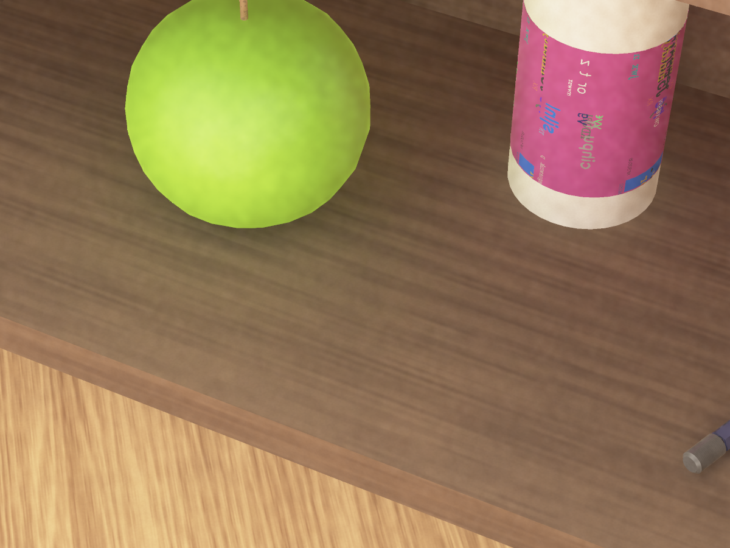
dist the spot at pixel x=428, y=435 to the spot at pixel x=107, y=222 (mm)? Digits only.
142
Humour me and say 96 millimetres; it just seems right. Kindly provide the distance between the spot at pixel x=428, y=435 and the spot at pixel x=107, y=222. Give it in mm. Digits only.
142
